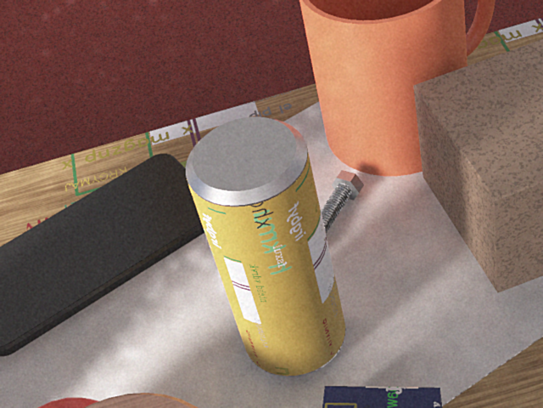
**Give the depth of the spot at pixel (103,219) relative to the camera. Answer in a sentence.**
The spot at pixel (103,219) is at a depth of 59.4 cm.

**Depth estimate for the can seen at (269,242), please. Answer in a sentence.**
In camera coordinates, the can seen at (269,242) has a depth of 42.6 cm.

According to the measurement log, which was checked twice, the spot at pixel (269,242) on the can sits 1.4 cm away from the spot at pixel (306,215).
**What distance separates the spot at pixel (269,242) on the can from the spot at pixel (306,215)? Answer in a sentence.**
Between the spot at pixel (269,242) on the can and the spot at pixel (306,215), the distance is 1.4 cm.

